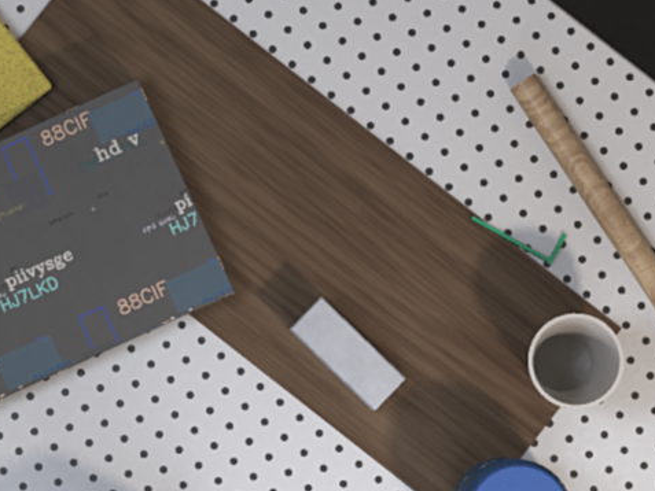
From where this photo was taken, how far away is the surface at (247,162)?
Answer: about 3.01 meters
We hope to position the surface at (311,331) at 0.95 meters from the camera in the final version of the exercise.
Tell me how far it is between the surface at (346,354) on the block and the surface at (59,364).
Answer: about 0.23 meters
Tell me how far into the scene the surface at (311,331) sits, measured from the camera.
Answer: about 2.95 meters
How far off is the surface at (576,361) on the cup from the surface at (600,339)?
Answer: about 0.07 meters
